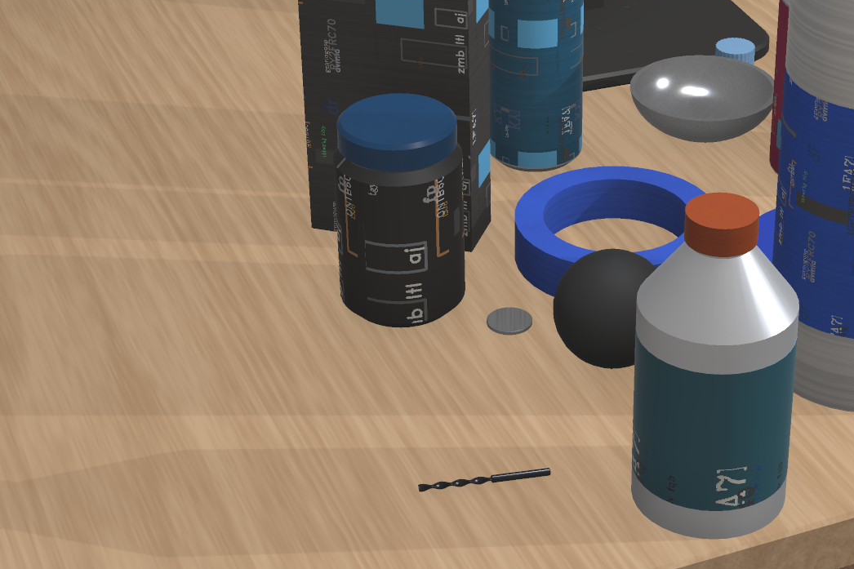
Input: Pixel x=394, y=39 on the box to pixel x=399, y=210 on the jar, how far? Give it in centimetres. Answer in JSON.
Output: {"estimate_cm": 10}
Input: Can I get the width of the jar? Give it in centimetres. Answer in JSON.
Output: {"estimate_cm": 6.1}
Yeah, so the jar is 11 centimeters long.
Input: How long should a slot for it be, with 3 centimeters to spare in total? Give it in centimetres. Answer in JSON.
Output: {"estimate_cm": 14}
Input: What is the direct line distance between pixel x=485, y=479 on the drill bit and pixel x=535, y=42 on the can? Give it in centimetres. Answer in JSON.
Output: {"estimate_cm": 28.3}
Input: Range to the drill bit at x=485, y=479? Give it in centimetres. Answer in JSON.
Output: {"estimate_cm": 89.5}
